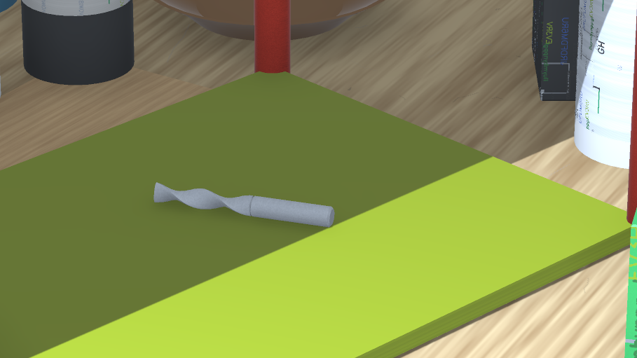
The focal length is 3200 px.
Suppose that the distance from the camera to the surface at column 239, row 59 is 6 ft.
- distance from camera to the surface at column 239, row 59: 6 ft
